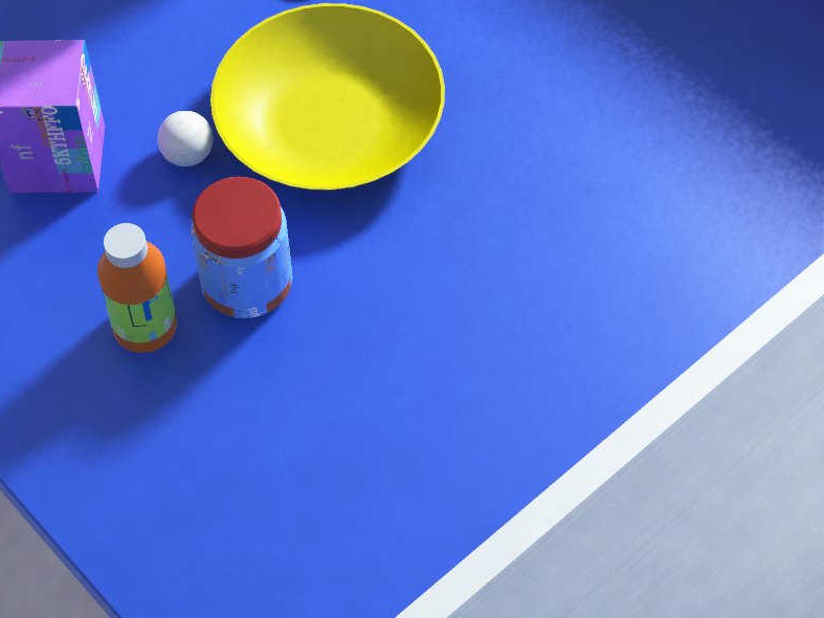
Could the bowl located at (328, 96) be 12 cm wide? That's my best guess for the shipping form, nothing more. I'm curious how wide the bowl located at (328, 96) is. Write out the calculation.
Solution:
Distance from the camera ~ 157.6 cm
Opposite edges: (210, 96), (444, 96)
Apparent size = 444 - 210 = 234 px
Focal length ~ 1970 px
Actual size = distance from the camera * apparent size / focal length = 157.6 * 234 / 1970 = 18.7 cm
